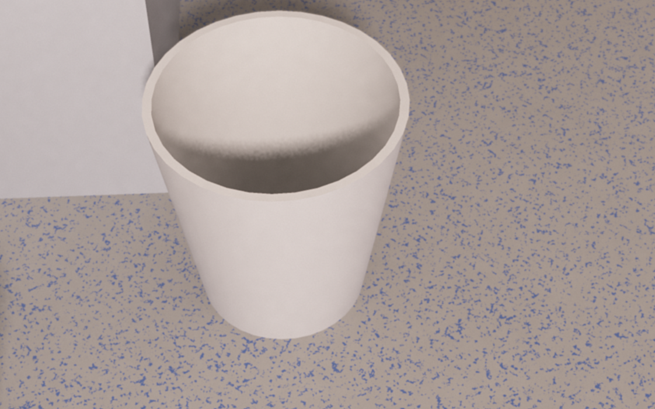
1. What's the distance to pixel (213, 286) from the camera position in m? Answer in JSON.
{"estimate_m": 0.455}
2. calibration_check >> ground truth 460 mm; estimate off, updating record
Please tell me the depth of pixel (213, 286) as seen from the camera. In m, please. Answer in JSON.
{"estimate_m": 0.46}
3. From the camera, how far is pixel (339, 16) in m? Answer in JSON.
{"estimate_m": 0.588}
